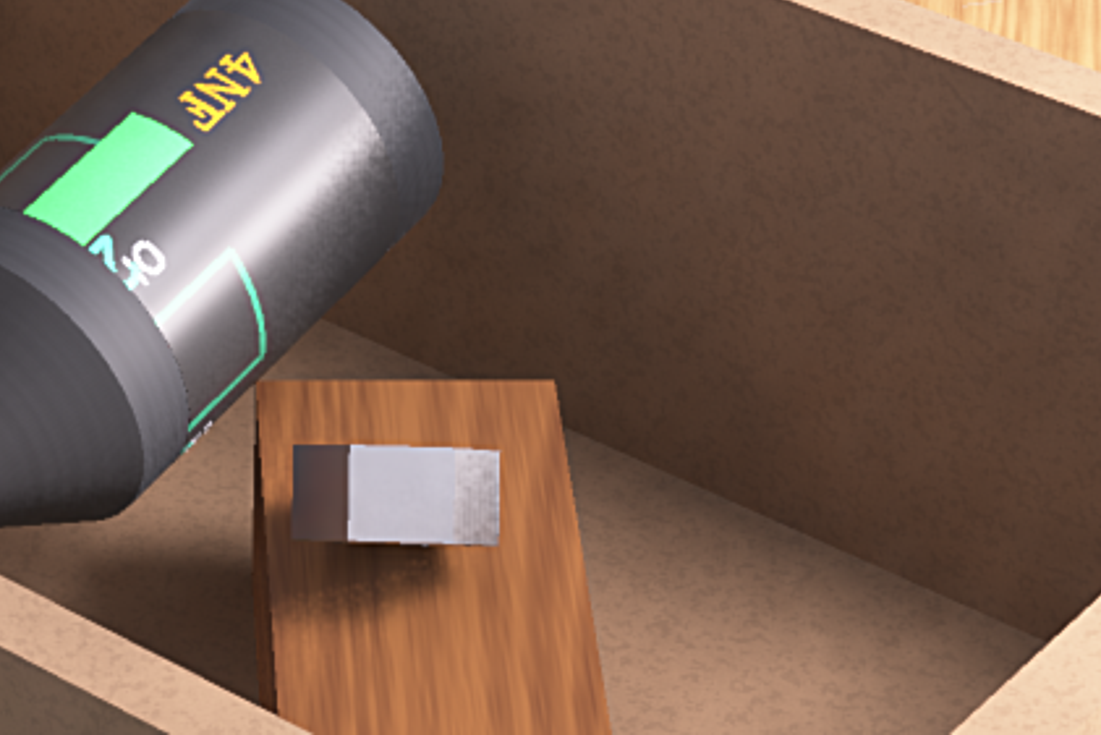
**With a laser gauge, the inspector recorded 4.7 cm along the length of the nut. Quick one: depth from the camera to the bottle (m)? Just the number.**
1.167

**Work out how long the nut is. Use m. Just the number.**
0.047

